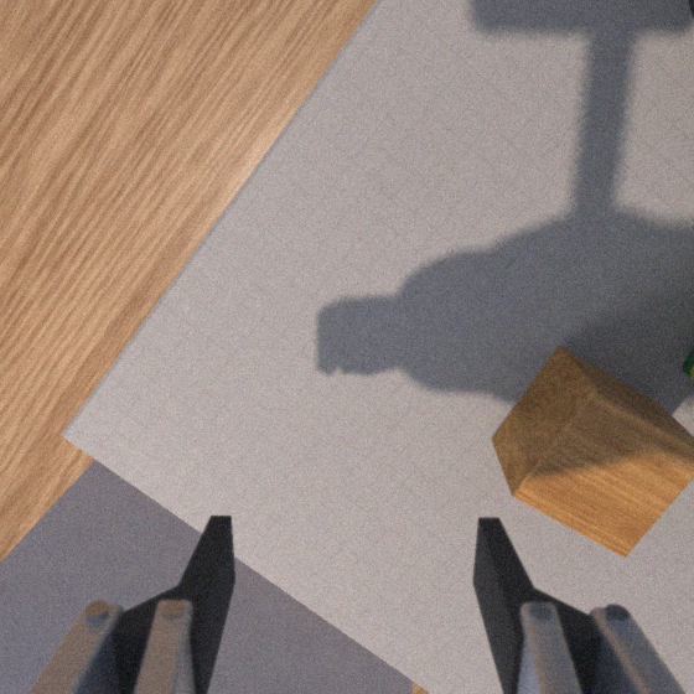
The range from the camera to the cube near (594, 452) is 22 centimetres.
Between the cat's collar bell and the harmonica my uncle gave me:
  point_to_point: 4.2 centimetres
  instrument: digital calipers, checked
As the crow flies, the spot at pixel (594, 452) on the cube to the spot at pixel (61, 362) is 96 centimetres.
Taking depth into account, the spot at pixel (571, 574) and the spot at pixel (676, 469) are 10 centimetres apart.
